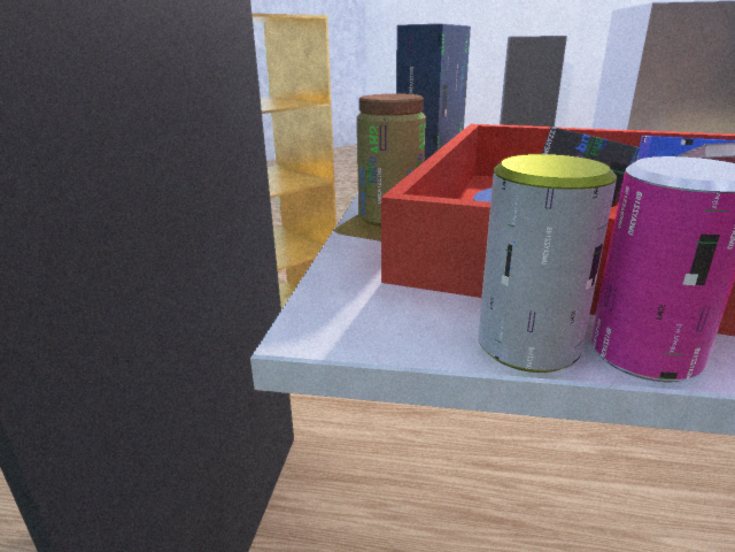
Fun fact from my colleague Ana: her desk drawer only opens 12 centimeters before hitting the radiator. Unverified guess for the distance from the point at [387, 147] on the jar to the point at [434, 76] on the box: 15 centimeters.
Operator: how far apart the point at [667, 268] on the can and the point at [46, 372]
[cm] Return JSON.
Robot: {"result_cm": 47}
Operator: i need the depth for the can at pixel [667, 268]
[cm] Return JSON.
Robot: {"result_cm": 26.8}
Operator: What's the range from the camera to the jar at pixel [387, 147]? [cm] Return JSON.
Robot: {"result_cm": 51}
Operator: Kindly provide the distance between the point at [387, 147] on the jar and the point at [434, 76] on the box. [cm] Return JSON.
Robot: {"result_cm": 19.7}
